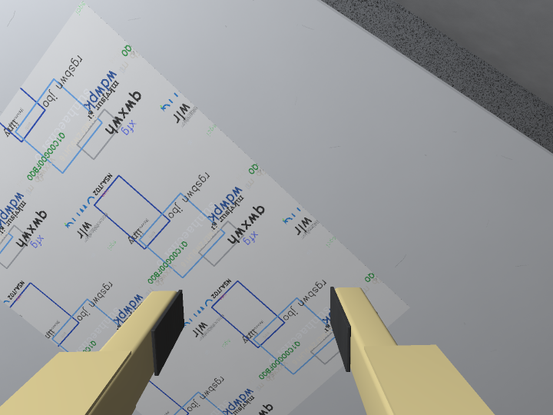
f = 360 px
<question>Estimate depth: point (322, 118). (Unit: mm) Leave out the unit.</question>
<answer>231</answer>
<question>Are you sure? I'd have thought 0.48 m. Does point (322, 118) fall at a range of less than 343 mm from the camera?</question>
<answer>Yes.</answer>
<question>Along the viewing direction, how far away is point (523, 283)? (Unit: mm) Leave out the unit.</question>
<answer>245</answer>
